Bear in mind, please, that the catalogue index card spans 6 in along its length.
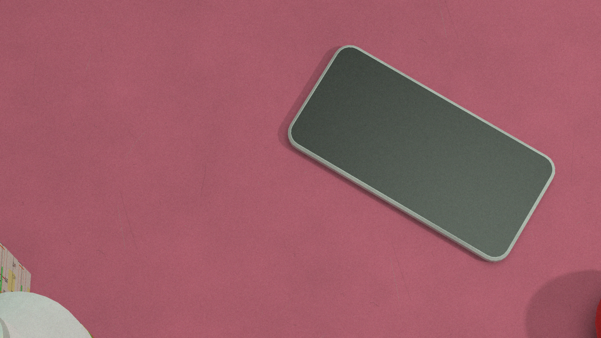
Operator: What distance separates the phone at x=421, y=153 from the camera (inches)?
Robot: 39.8 in from the camera.
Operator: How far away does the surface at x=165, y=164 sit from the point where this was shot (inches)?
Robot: It's about 40.1 in away.
